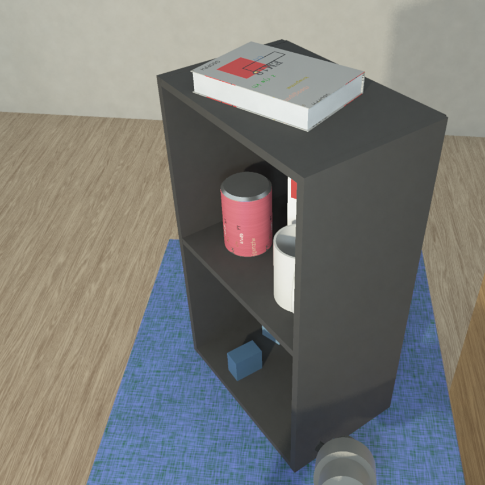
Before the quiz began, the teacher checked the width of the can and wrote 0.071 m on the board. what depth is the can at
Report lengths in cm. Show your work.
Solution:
True size ≈ 7.1 cm (given)
Edges: (222, 214), (271, 214)
Apparent size = 271 − 222 = 49 px
Focal length ≈ 590 px
Depth = focal length × true size ÷ apparent size = 590 × 7.1 ÷ 49 = 85.5 cm
